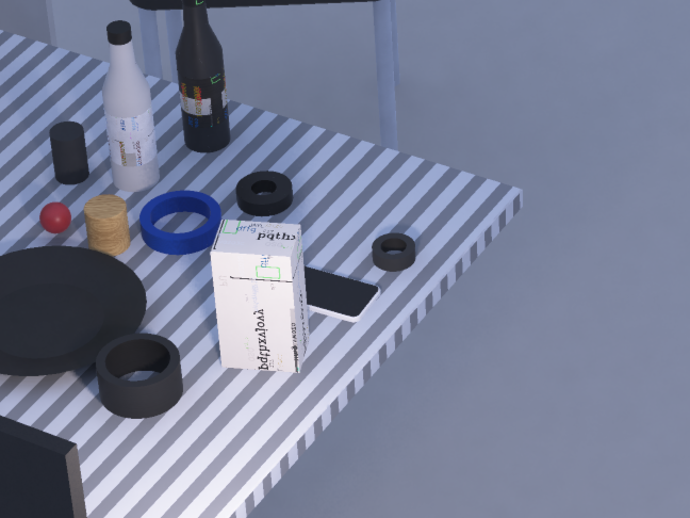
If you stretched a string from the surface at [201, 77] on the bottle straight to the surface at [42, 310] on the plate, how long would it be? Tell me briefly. I'd say 0.39 m.
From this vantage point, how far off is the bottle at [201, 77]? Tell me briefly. Looks like 3.97 m.
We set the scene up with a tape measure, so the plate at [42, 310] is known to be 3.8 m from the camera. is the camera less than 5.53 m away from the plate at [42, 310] yes
